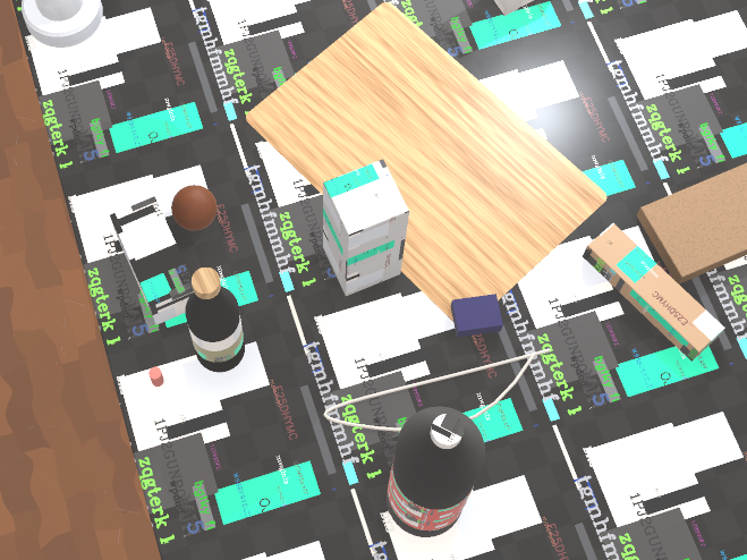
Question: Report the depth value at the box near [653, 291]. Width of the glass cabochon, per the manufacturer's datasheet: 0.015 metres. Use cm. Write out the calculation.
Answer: Real span ≈ 5.5 cm
Endpoints: (636, 308), (668, 274)
Span in pixels = √((668 − 636)² + (308 − 274)²) = 47 px
Focal length ≈ 1370 px
Distance from the camera = focal length × real span ÷ span in pixels = 1370 × 5.5 ÷ 47 = 160.3 cm
